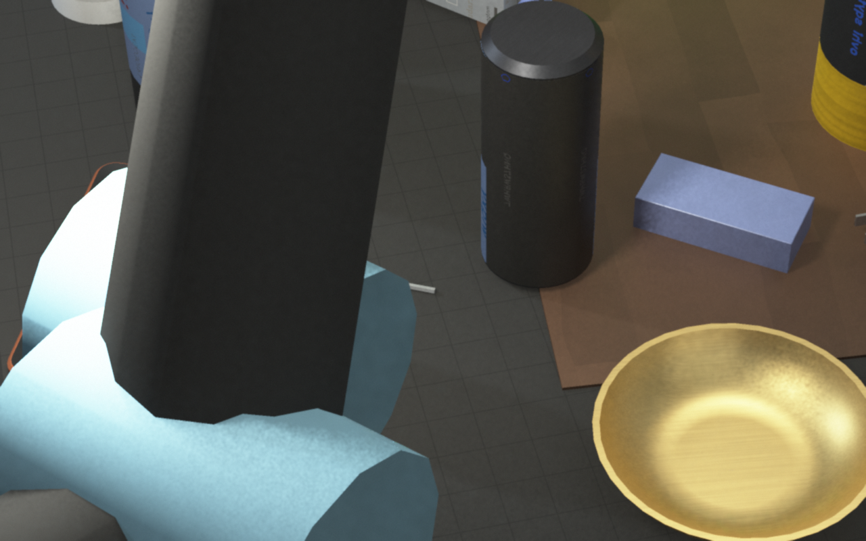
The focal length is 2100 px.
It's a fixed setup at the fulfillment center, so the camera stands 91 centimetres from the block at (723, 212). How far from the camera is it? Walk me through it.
Depth = 91.0 cm, as given
Answer: 91.0 cm
